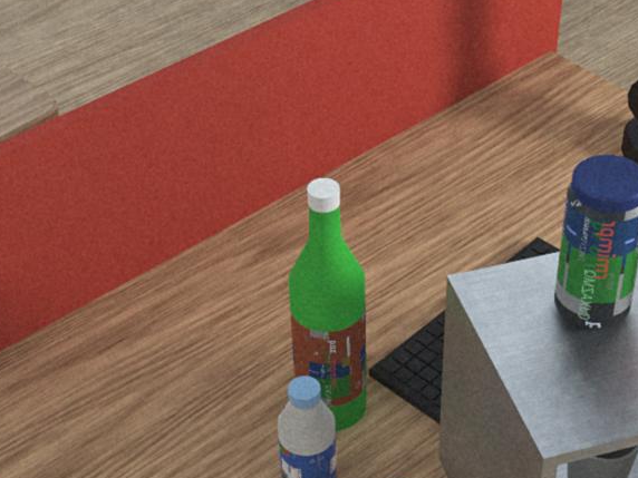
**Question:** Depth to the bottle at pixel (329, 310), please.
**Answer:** roughly 1.249 meters

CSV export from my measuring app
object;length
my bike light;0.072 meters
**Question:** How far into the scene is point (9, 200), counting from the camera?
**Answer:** roughly 1.369 meters

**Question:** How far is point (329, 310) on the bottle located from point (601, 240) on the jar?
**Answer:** roughly 0.31 meters

